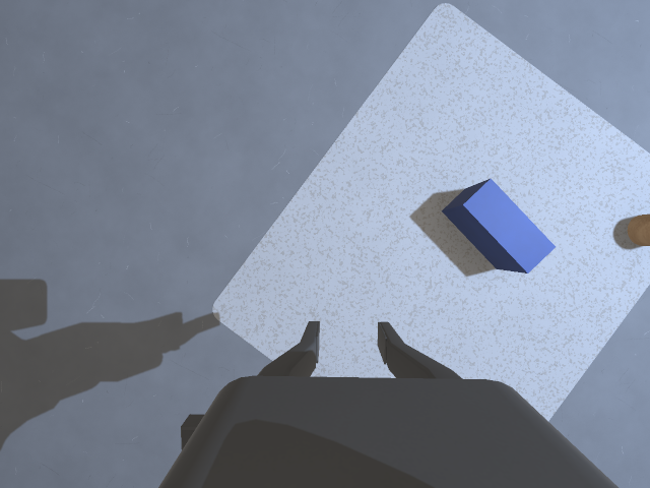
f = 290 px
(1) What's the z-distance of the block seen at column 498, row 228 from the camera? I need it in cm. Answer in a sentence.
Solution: Relative to the camera, the block seen at column 498, row 228 sits at a depth of 27.1 centimeters.
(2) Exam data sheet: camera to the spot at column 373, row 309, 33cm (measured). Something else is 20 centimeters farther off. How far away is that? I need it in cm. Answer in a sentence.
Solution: That would be 53 centimeters.
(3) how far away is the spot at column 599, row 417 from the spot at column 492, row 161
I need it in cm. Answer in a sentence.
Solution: In the real scene, the spot at column 492, row 161 and the spot at column 599, row 417 are separated by 31.7 centimeters, point to point.
